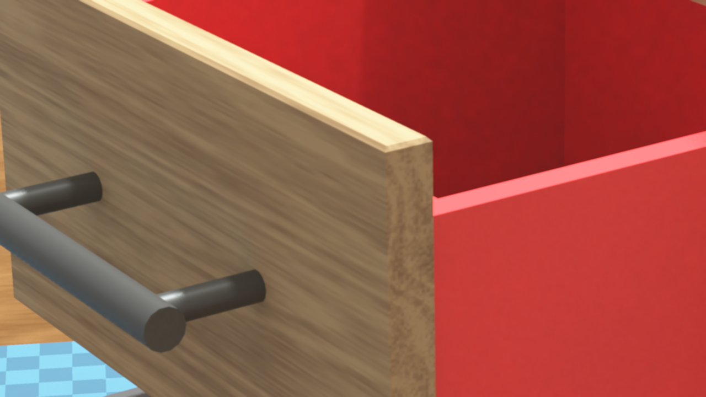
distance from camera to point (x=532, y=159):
81.9 cm
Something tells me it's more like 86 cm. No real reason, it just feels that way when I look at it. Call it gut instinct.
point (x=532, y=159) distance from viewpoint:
81.9 cm
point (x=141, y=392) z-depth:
76.9 cm
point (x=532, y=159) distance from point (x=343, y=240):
24.9 cm
